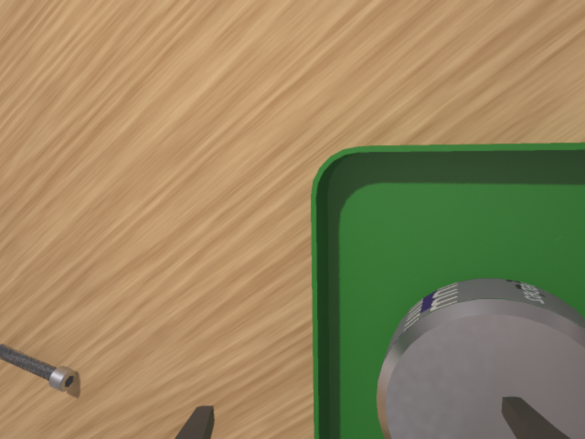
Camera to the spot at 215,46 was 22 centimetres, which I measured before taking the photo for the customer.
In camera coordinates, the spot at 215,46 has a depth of 22 centimetres.
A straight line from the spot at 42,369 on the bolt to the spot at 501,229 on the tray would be 24.9 centimetres long.
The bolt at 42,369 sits 27.3 centimetres from the camera.
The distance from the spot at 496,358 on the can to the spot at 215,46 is 17.2 centimetres.
